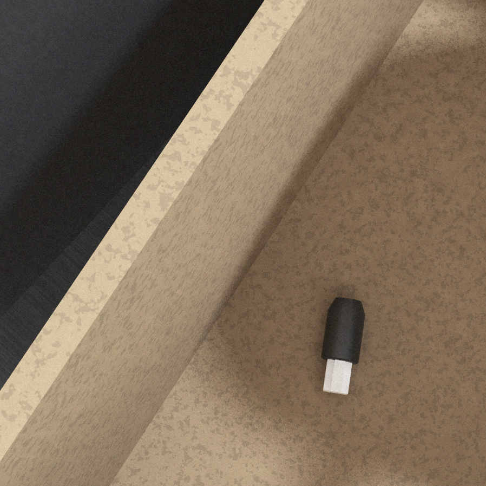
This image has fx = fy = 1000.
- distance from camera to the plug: 18.4 inches
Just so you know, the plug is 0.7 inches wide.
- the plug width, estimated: 0.7 inches
